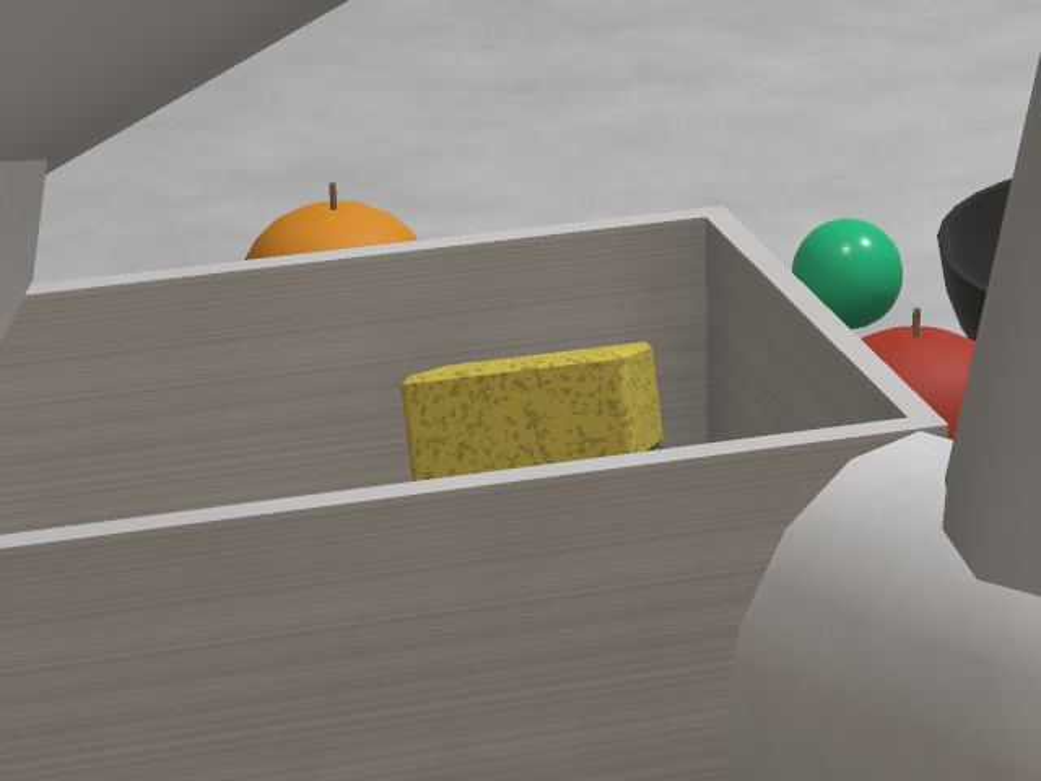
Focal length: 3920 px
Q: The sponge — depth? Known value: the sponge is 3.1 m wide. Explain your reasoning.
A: 3.1 m can't be right, so I'll go by the picture.
Physical size ≈ 3.1 cm
Endpoints: (525, 357), (538, 464)
Size in the image = √((538 - 525)² + (464 - 357)²) = 108 px
Distance = focal length · physical size / size in the image = 3920 · 3.1 / 108 = 112.5 cm
